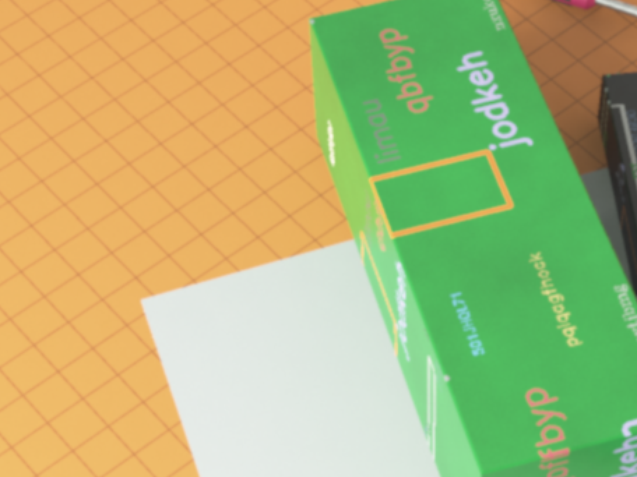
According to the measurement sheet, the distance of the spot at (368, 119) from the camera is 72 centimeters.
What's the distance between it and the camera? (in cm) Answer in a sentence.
The camera is 72 centimeters from the spot at (368, 119).
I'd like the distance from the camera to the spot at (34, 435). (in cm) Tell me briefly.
Depth: 72.9 centimeters.
